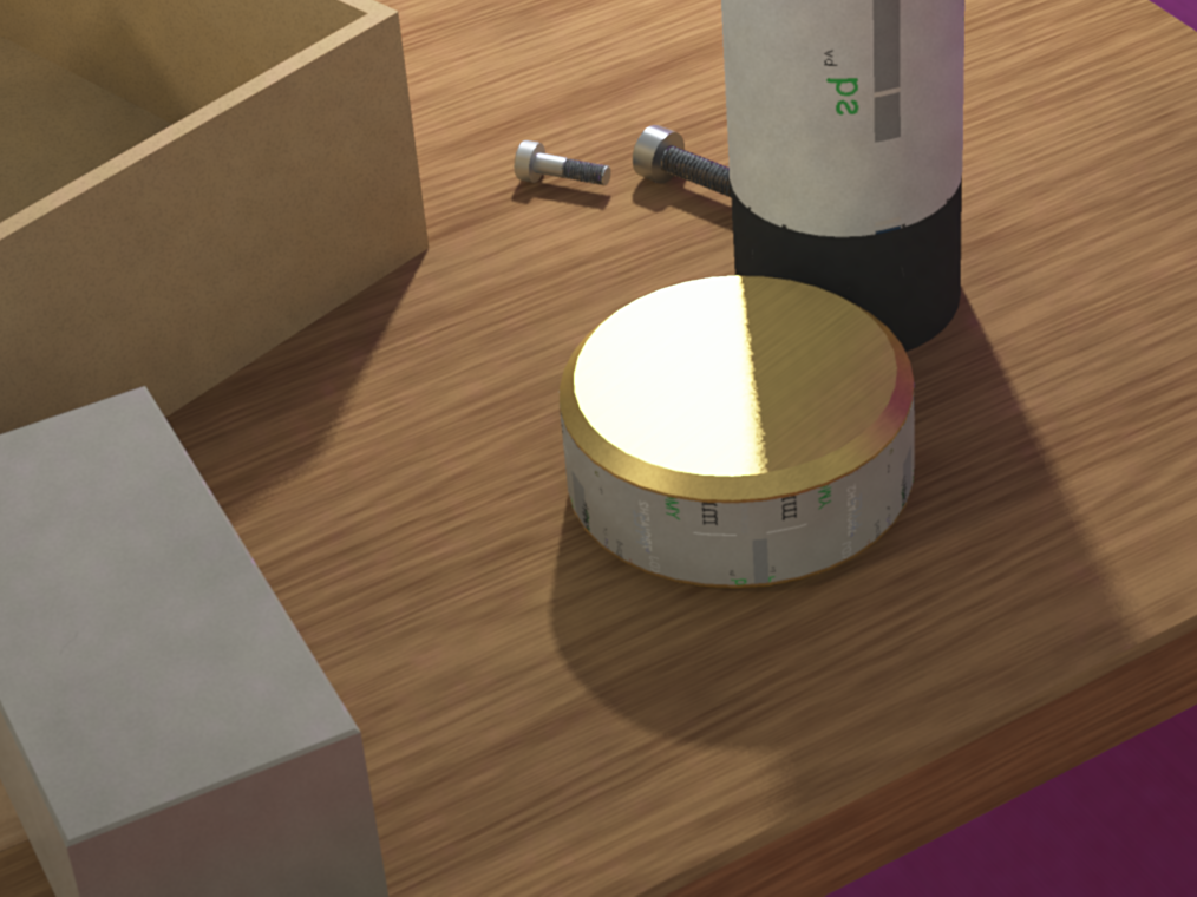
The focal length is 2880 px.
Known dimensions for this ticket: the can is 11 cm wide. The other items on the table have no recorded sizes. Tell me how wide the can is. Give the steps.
Real span ~ 11.0 cm (given)
So the width is 11.0 cm.
